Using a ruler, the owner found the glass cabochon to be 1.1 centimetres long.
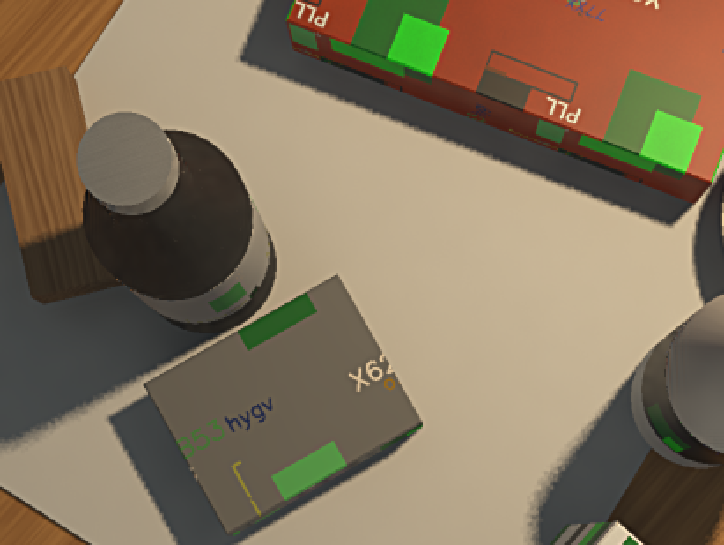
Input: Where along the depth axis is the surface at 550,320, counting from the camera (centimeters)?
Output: 81 centimetres.
